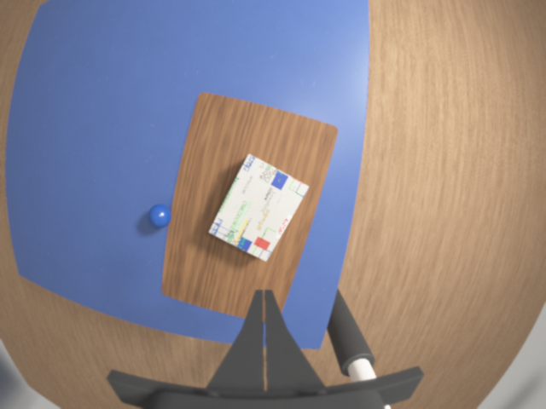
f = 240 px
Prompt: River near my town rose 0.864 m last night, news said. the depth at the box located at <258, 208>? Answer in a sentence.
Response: The box located at <258, 208> has a depth from the camera of 0.365 m.

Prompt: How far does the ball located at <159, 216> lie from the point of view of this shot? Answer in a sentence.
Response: In camera coordinates, the ball located at <159, 216> has a depth of 0.367 m.

